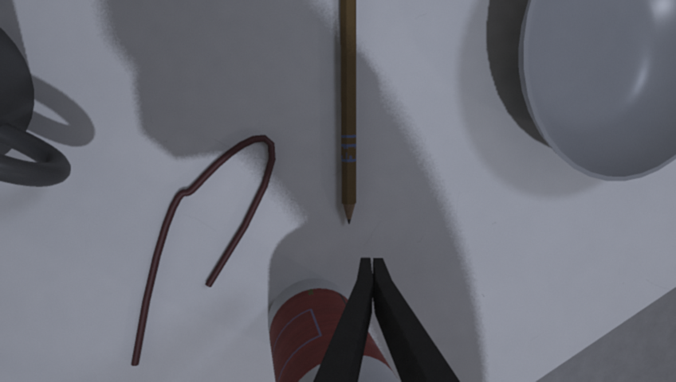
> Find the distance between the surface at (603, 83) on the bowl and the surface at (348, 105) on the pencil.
19.6 centimetres.
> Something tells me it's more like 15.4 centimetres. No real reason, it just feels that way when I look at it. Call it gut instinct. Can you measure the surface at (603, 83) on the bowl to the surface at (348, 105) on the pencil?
19.6 centimetres.
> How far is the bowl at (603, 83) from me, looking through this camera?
26.8 centimetres.
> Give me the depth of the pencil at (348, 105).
21.8 centimetres.
